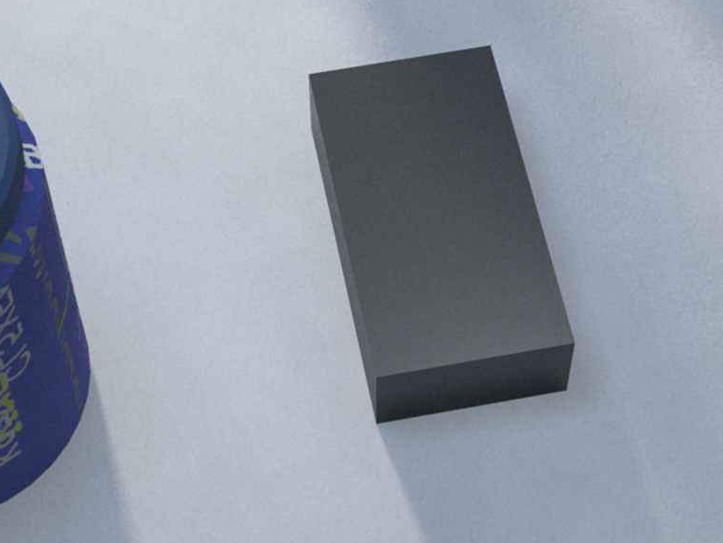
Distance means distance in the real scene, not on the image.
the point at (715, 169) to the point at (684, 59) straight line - 43 mm
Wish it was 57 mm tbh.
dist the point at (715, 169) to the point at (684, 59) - 43 mm
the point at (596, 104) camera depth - 631 mm
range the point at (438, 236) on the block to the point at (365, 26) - 103 mm
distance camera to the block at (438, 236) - 573 mm
